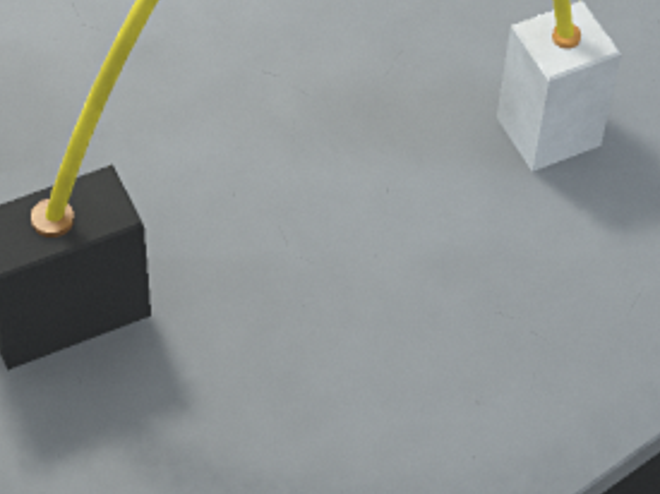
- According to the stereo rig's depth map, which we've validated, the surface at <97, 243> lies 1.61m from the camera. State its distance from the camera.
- 1.61m
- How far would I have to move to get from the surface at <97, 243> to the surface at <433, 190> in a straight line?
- ~0.35m
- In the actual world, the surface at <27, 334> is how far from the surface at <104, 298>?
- ~0.07m
